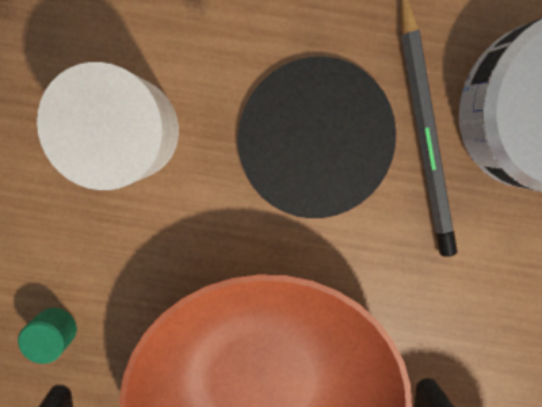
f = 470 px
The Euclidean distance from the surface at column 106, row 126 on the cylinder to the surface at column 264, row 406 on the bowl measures 7.3 inches.
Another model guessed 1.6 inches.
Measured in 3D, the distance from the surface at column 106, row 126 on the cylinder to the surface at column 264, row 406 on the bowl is 7.3 inches.
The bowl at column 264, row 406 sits 11 inches from the camera.
